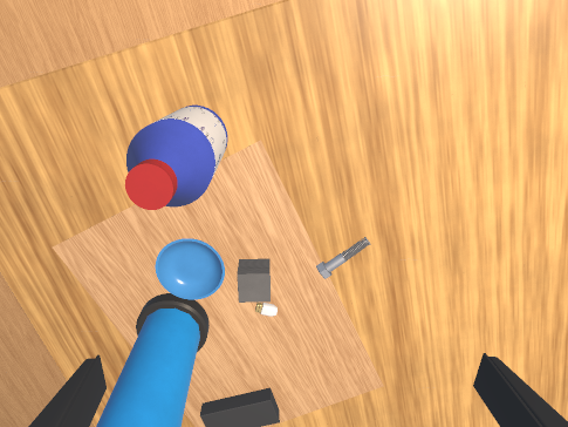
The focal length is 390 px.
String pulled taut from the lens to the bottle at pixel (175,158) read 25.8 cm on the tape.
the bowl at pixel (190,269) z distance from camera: 45.7 cm
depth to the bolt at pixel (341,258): 44.9 cm
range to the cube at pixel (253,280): 42.9 cm
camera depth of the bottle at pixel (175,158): 25.8 cm
